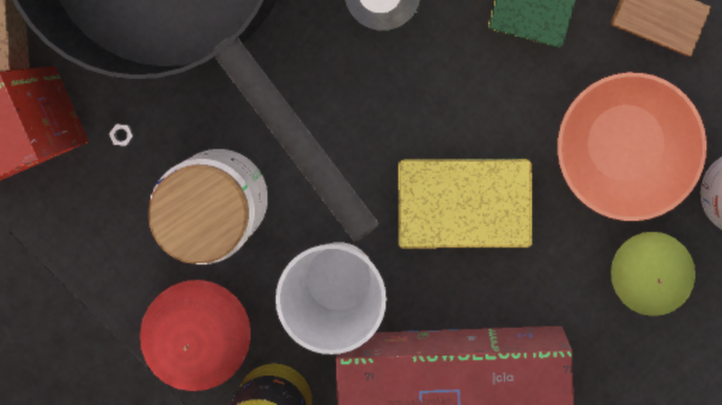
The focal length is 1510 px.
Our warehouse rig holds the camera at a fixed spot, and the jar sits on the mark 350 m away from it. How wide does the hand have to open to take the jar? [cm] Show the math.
350 m can't be right, so I'll go by the picture.
Depth ~ 108.5 cm
Edge pixels: (170, 168), (243, 242)
Apparent size = sqrt((243 - 170)**2 + (242 - 168)**2) = 104 px
Actual size = depth * apparent size / focal length = 108.5 * 104 / 1510 = 7.5 cm
